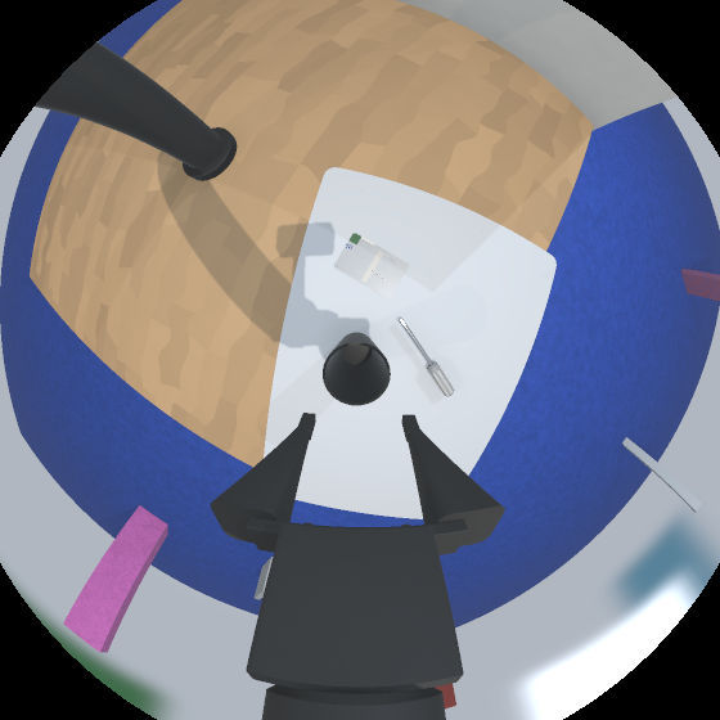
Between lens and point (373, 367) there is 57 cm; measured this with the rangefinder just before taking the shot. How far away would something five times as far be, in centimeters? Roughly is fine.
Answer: 285 cm
